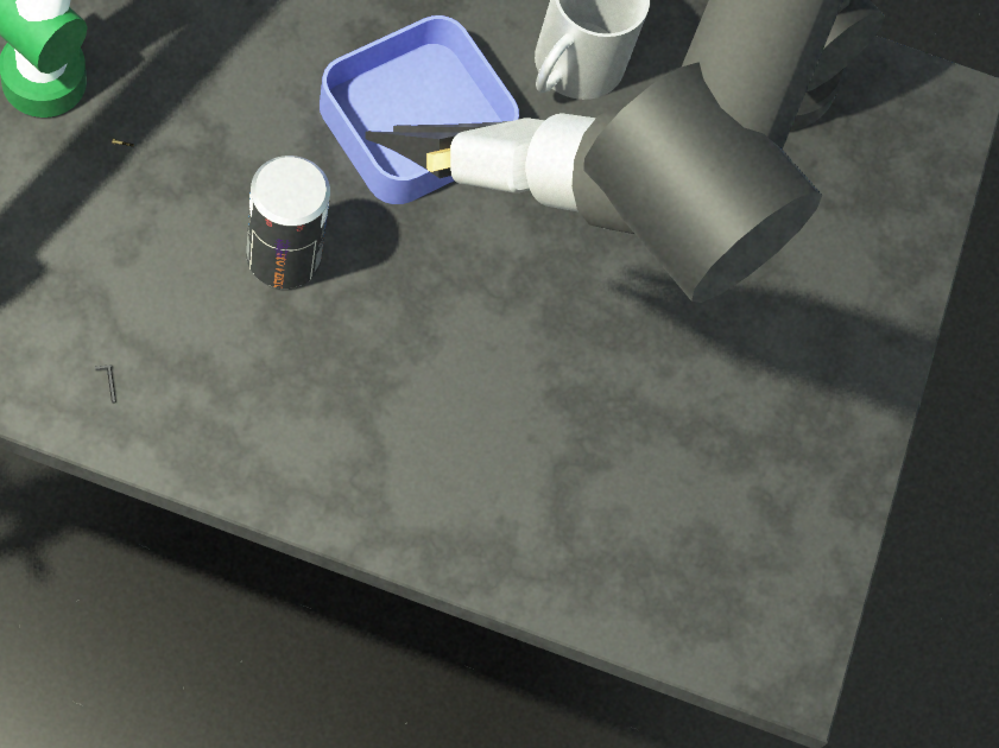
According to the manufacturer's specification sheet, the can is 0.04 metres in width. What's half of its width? That comes to 0.02 metres.
